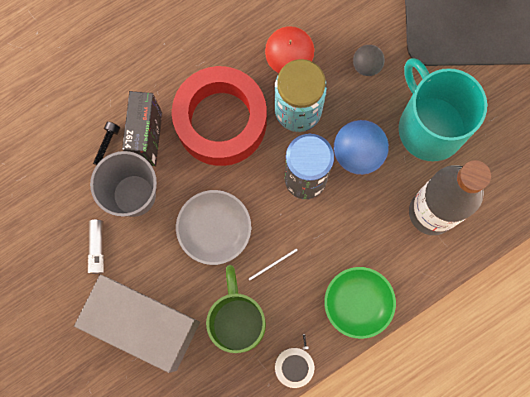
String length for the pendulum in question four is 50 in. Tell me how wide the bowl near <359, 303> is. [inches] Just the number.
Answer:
3
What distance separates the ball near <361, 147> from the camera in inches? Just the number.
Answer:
40
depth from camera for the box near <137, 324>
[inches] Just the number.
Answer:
38
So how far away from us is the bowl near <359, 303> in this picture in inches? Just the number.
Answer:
41
